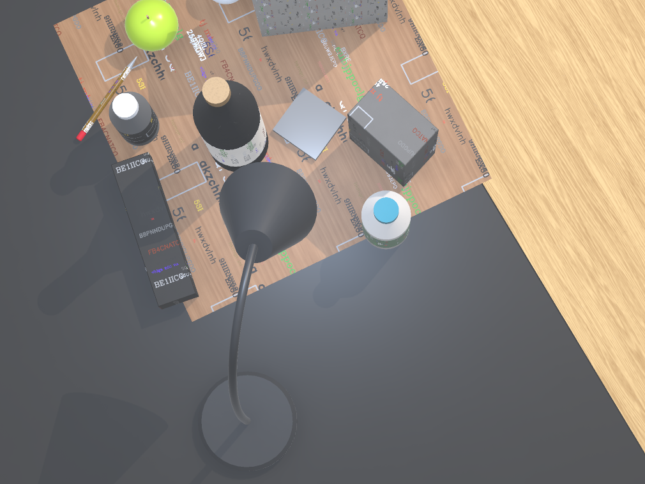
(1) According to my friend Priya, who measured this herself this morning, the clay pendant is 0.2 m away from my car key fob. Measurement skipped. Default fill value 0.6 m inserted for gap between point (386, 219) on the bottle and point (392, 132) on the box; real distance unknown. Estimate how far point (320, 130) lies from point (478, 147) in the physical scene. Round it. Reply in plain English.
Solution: Measured in 3D, the distance from point (478, 147) to point (320, 130) is 0.8 m.
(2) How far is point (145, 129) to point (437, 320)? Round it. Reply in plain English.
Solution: Measured point to point, point (145, 129) and point (437, 320) are 0.4 m apart.
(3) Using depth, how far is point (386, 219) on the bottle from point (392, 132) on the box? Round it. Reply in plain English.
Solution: The vector from point (386, 219) on the bottle to point (392, 132) on the box has a length of 0.1 m.
